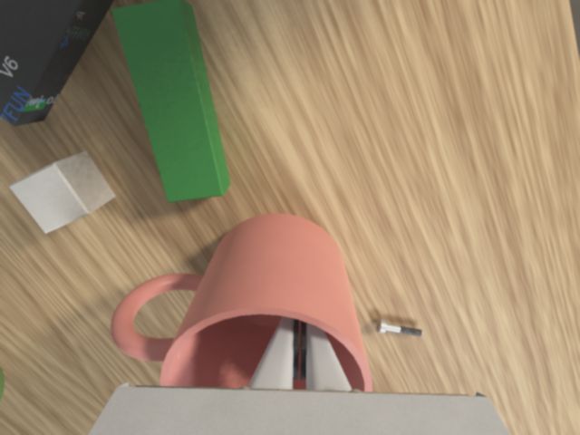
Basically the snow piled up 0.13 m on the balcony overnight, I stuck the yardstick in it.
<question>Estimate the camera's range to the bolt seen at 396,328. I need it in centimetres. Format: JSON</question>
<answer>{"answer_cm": 23.5}</answer>
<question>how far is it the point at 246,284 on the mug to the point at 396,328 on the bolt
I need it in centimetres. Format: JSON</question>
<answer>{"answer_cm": 13.8}</answer>
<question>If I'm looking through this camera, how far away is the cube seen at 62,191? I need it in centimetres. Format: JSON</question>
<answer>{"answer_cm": 17.8}</answer>
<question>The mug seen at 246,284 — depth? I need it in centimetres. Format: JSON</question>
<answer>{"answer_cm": 14.2}</answer>
